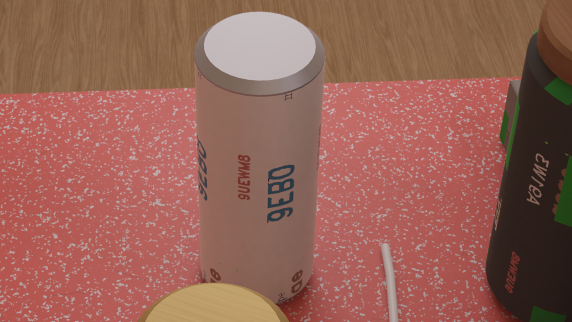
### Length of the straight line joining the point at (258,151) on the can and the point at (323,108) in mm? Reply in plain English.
The point at (258,151) on the can and the point at (323,108) are 179 millimetres apart.

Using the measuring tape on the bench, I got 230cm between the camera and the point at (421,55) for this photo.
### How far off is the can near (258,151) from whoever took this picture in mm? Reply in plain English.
The depth of the can near (258,151) is 528 millimetres.

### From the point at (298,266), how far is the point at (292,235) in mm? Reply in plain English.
The straight-line distance between the point at (298,266) and the point at (292,235) is 24 millimetres.

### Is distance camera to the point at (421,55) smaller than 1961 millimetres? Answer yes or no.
no

